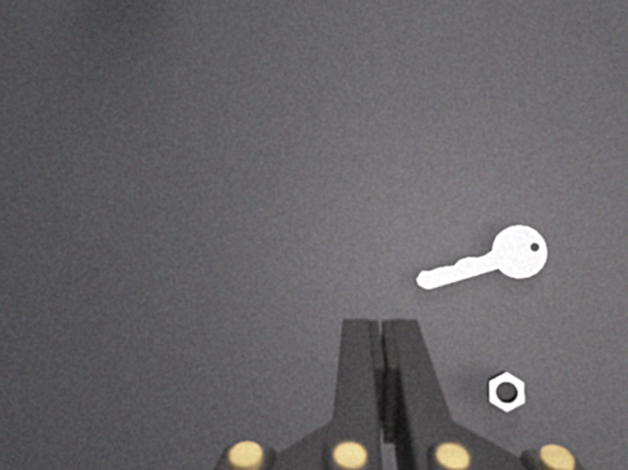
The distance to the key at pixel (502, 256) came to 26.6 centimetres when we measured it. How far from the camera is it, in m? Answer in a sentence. The depth at the key at pixel (502, 256) is 0.266 m.
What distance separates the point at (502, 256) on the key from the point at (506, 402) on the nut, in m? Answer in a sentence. As the crow flies, the point at (502, 256) on the key to the point at (506, 402) on the nut is 0.067 m.
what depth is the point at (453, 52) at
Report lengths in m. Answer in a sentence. Relative to the camera, the point at (453, 52) sits at a depth of 0.279 m.
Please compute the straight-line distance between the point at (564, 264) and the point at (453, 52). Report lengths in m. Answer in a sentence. The 3D distance between the point at (564, 264) and the point at (453, 52) comes to 0.117 m.
